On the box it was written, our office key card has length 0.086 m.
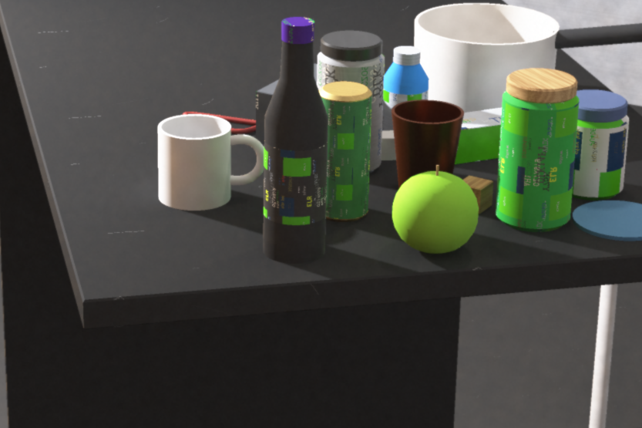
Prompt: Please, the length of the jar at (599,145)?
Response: 0.11 m

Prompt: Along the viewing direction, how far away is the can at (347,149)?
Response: 1.81 m

